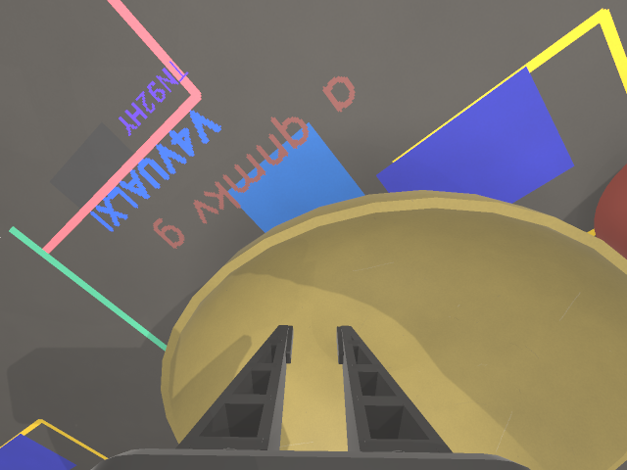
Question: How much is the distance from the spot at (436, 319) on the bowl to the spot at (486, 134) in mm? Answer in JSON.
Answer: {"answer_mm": 96}

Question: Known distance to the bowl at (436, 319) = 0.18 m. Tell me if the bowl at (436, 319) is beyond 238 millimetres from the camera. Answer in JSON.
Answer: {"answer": false}

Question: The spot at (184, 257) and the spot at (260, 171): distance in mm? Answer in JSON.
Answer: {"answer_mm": 64}

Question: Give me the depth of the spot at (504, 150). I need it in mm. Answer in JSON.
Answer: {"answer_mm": 143}

